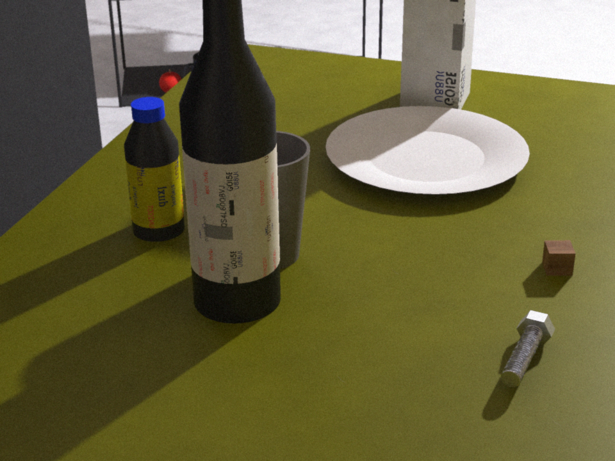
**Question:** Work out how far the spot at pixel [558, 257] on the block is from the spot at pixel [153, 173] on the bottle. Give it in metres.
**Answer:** 0.375 m

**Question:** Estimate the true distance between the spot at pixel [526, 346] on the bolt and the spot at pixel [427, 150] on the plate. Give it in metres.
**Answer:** 0.39 m

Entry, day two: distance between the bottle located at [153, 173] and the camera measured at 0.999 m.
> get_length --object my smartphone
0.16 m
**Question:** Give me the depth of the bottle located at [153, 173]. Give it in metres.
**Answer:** 0.999 m

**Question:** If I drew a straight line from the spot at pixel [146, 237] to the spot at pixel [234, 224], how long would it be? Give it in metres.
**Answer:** 0.193 m

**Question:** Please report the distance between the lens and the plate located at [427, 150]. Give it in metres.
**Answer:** 1.194 m

